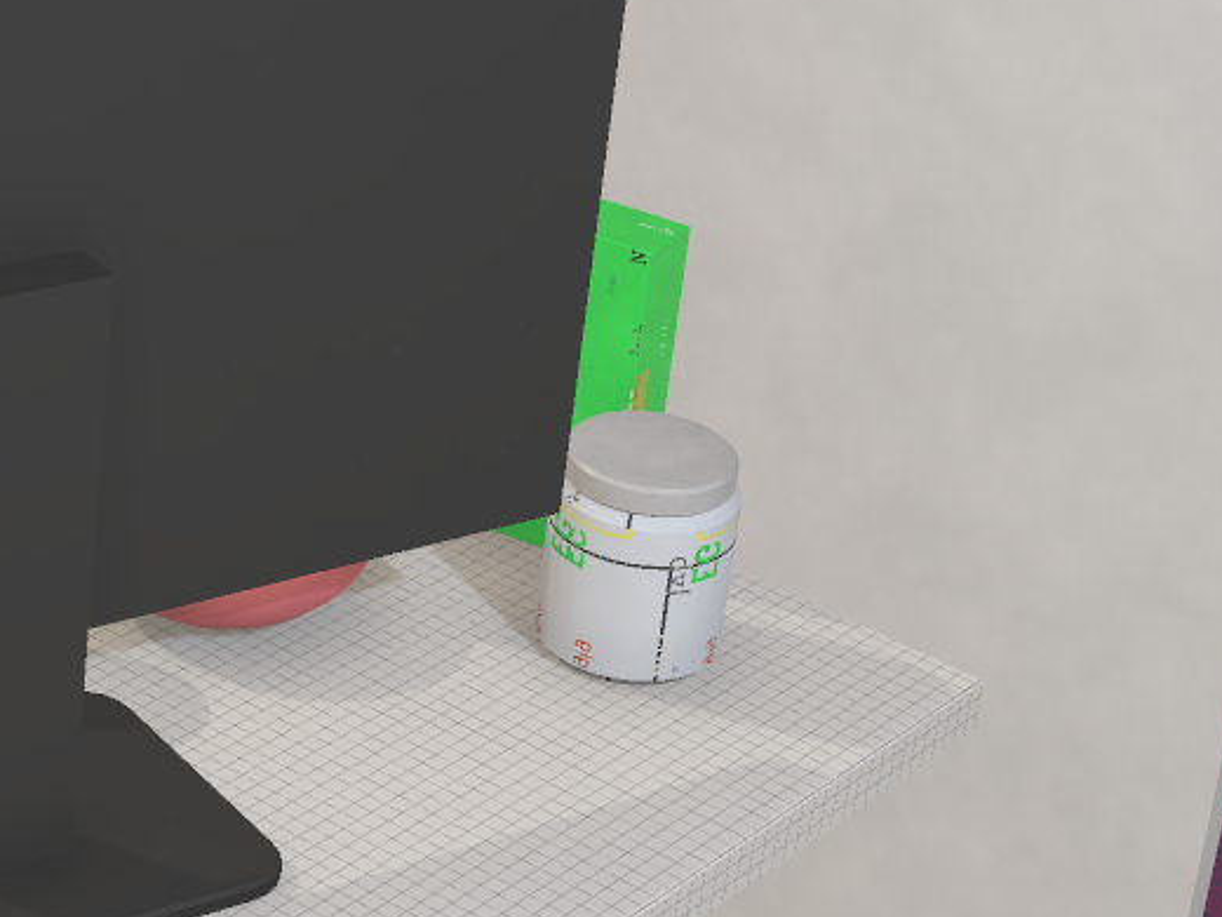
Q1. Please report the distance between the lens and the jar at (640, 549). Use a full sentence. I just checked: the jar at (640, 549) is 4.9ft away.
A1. The camera sees the jar at (640, 549) at a depth of 4.9ft.

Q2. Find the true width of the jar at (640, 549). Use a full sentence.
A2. The true width of the jar at (640, 549) is 0.2ft.

